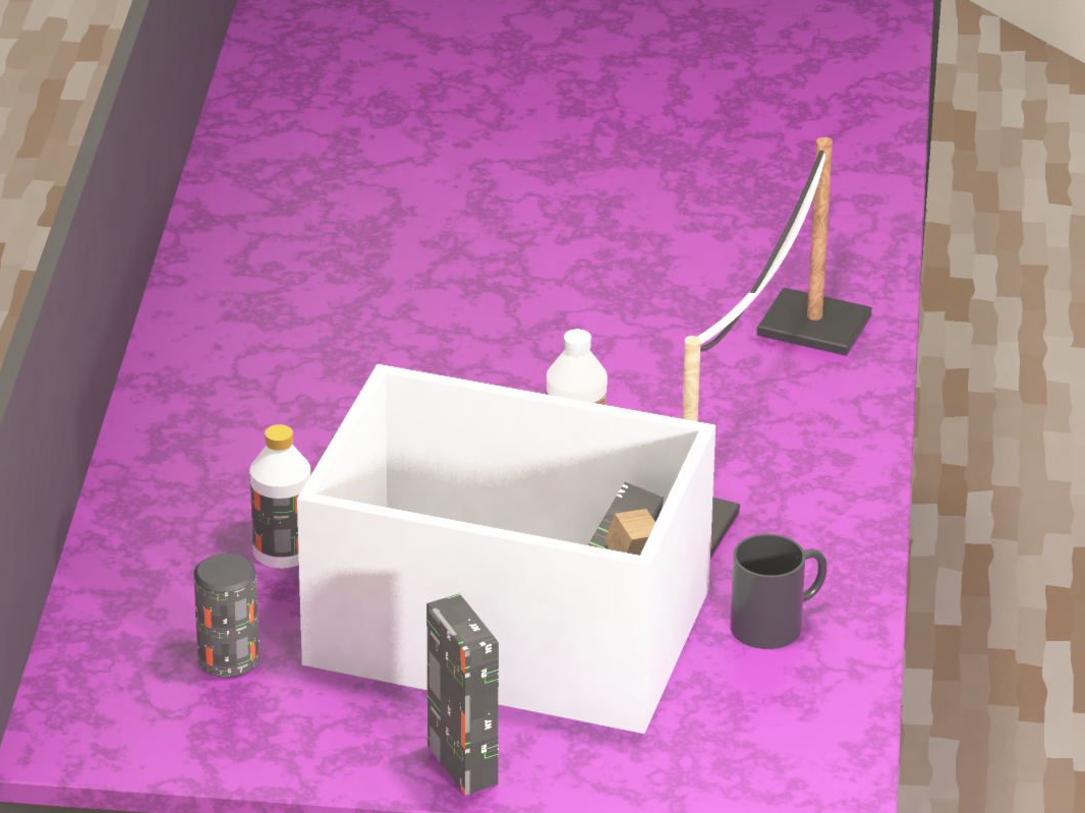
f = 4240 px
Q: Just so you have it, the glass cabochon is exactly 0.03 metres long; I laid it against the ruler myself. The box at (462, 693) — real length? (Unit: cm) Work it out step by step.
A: Depth ≈ 433.2 cm
Edges: (462, 597), (462, 791)
Size in pixels = 791 - 597 = 194 px
Actual size = depth × size in pixels / focal length = 433.2 × 194 / 4240 = 19.8 cm
